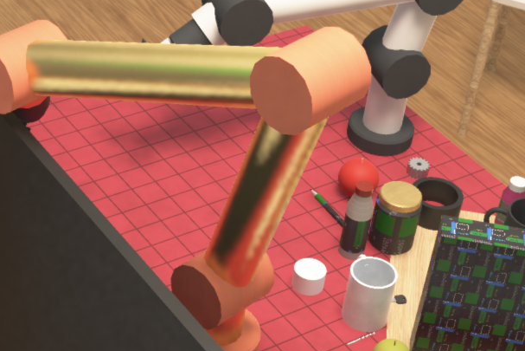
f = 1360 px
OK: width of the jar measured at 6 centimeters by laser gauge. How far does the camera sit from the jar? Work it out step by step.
Real span = 6.0 cm (given)
Edges: (373, 212), (417, 223)
Span in the image = sqrt((417 - 373)^2 + (223 - 212)^2) = 45 px
Depth = focal length * real span / span in the image = 1360 * 6.0 / 45 = 181.3 cm
